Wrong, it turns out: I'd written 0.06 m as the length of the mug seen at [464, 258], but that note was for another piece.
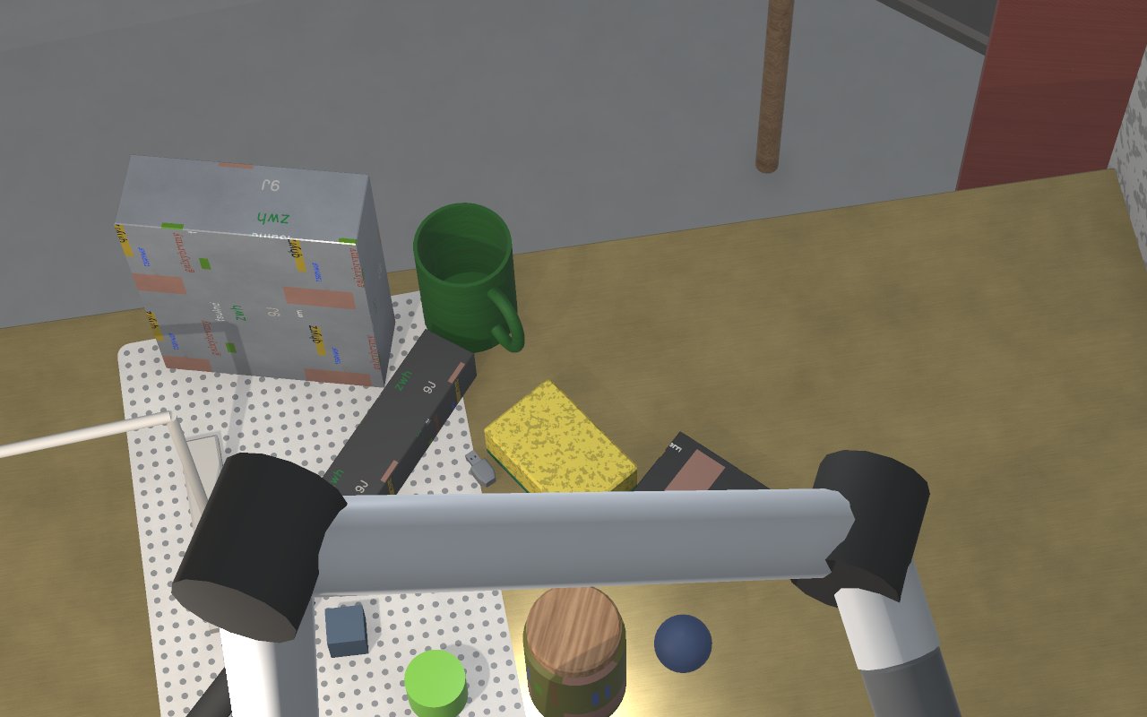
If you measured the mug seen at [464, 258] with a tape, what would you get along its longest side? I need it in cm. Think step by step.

Depth ~ 186.8 cm
Opposite edges: (456, 204), (476, 351)
Size in pixels = sqrt((476 - 456)**2 + (351 - 204)**2) = 148 px
Focal length ~ 2390 px
Actual size = depth * size in pixels / focal length = 186.8 * 148 / 2390 = 11.6 cm
